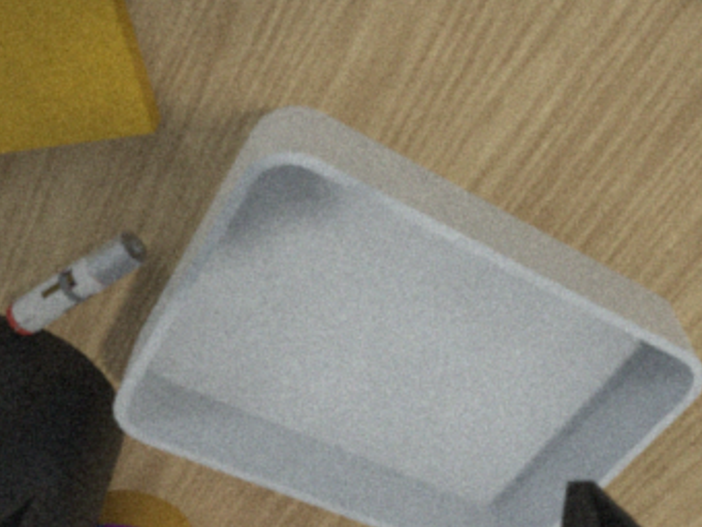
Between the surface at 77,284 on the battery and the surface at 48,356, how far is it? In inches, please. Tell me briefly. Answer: Looks like 1.2 inches.
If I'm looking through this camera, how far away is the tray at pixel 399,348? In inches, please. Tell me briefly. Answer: Roughly 10.1 inches.
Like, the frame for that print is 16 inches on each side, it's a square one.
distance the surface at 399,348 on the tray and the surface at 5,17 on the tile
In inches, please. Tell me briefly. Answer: Estimated: 5.5 inches.
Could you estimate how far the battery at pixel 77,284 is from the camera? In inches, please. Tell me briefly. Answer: Roughly 9.3 inches.
